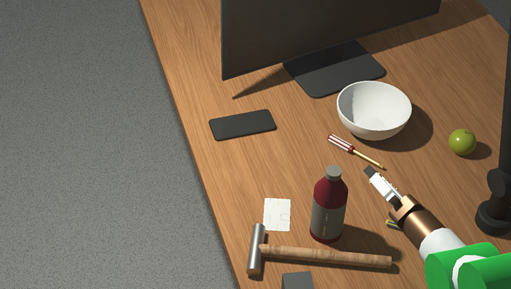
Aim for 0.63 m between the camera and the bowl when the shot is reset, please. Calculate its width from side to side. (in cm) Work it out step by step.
Depth ≈ 172.7 cm
Edge pixels: (337, 110), (411, 110)
Span in the image = 411 - 337 = 74 px
Focal length ≈ 760 px
Real span = depth × span in the image / focal length = 172.7 × 74 / 760 = 16.8 cm
